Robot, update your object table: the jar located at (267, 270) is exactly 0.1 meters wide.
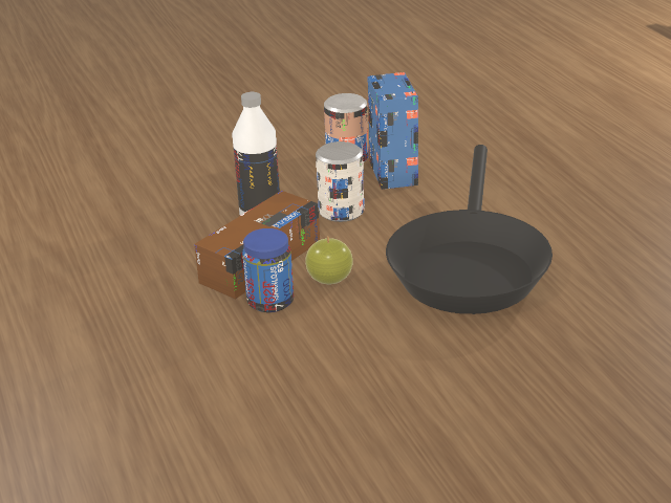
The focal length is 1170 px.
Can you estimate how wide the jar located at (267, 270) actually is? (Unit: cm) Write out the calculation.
Physical size: about 10.0 cm (given)
Answer: 10.0 cm
